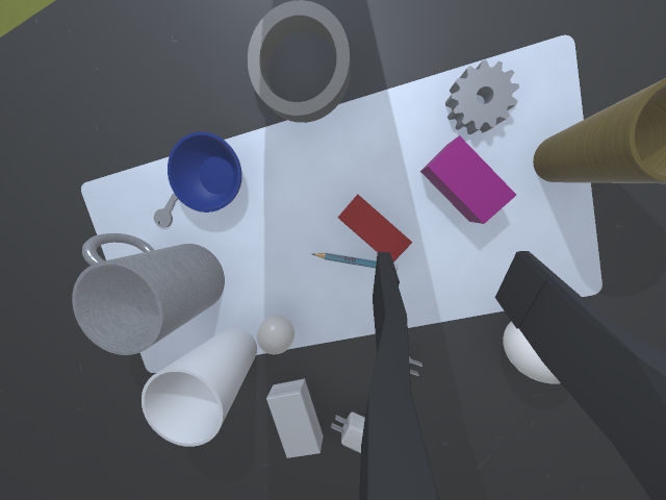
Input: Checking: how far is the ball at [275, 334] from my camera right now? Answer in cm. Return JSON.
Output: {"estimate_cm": 29.2}
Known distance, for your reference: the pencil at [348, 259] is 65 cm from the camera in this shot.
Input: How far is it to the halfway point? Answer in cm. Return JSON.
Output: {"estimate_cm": 32.5}
